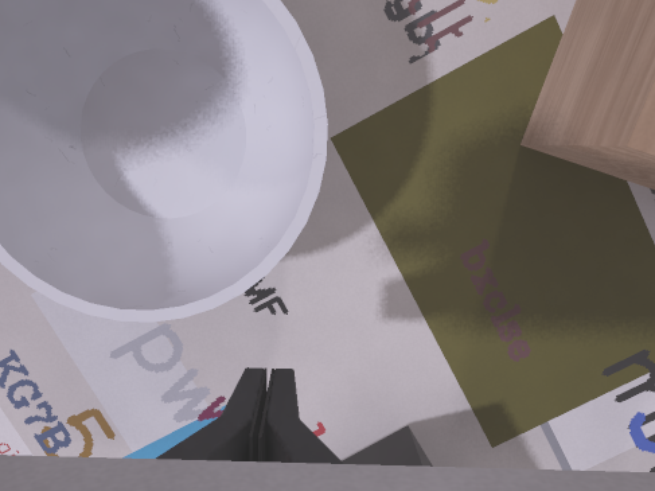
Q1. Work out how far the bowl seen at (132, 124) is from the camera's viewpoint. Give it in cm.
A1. Maybe 16.6 cm.

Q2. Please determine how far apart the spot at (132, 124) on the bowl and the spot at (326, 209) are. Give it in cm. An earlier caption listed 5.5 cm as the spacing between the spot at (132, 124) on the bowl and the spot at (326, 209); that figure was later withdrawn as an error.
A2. About 5.9 cm.

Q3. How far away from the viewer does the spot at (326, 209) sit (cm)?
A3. It's 17.6 cm away.

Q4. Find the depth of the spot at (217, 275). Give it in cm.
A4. 15.3 cm from the camera.

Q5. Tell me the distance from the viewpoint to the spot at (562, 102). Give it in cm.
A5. 15.4 cm, roughly.

